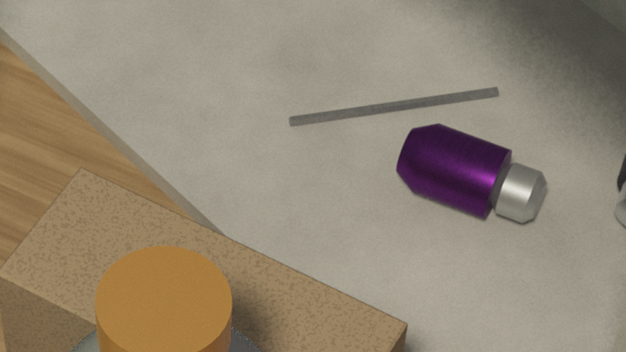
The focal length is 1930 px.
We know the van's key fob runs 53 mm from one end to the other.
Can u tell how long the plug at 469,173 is 46 mm
